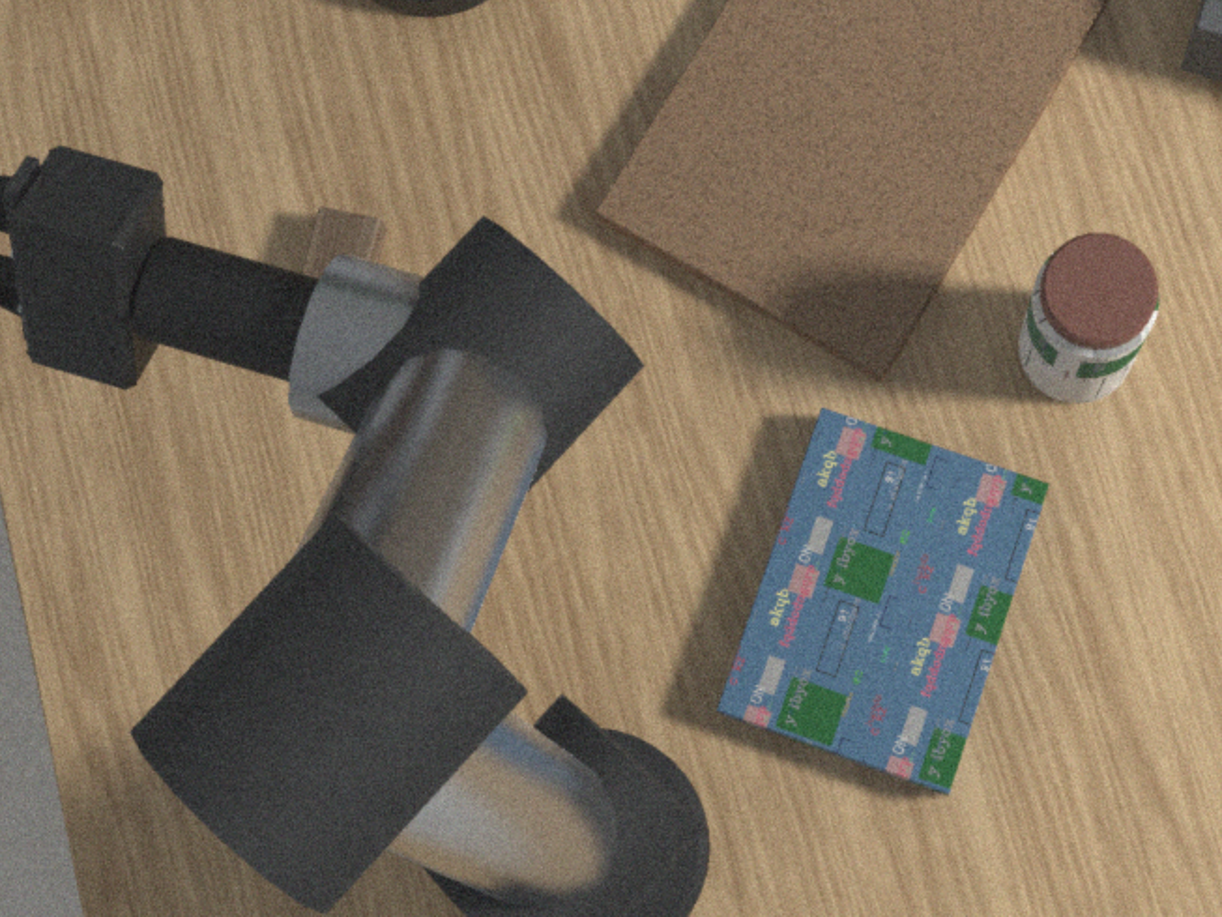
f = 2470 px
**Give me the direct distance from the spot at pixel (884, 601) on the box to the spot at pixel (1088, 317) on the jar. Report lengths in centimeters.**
20 cm.

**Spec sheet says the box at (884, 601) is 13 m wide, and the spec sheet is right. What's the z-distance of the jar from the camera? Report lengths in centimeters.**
122 cm.

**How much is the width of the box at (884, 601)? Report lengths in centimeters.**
It looks closer to 13 cm, so I'd double-check that 13 m.

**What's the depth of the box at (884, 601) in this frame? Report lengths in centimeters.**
131 cm.

